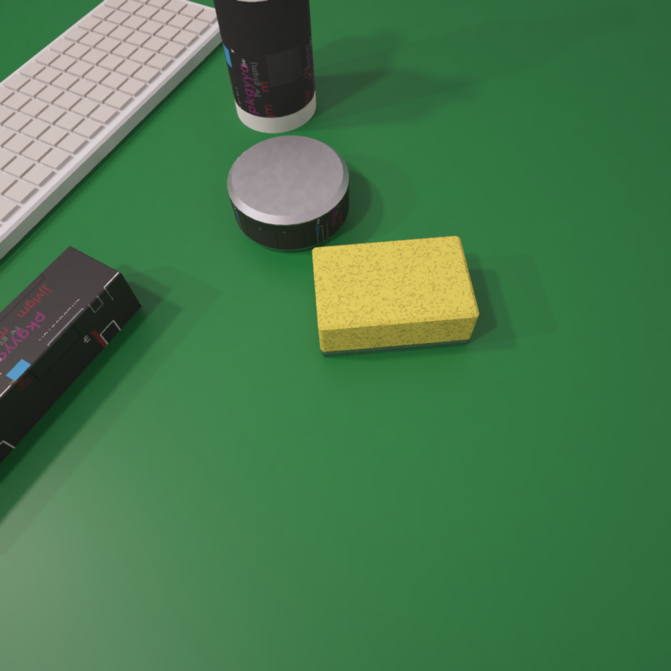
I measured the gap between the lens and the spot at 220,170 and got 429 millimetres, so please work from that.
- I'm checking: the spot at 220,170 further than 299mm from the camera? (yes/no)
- yes
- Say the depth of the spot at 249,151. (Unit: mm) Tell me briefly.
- The camera depth at the spot at 249,151 is 388mm.
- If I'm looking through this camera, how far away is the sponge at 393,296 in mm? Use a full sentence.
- The distance from the camera to the sponge at 393,296 is 322mm.
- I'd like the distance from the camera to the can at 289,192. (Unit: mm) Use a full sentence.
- The camera sees the can at 289,192 at a depth of 367mm.
